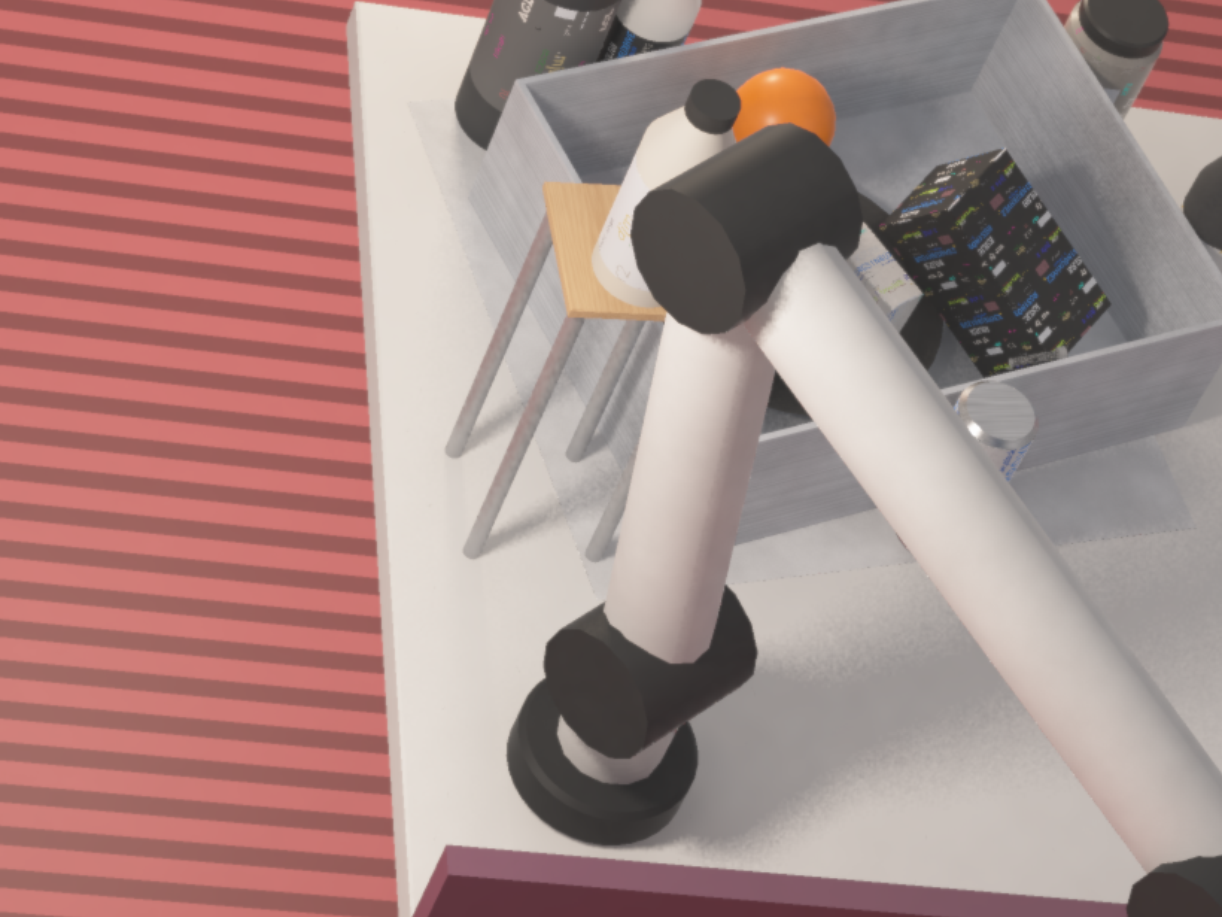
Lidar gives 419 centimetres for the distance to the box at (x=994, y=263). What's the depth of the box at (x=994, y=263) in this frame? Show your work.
Distance from the camera = 419.0 cm, as given
Answer: 419.0 cm
